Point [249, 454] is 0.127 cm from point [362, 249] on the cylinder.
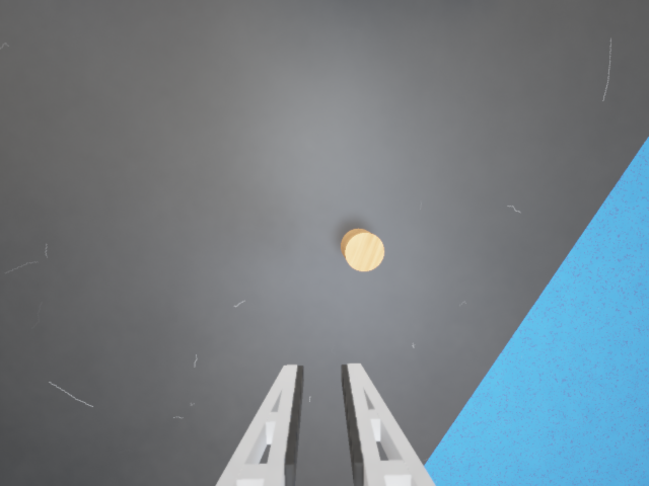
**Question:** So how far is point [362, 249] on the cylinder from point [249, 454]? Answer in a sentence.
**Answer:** About 0.127 meters, going by the photo. Is 0.127 cm a typo?

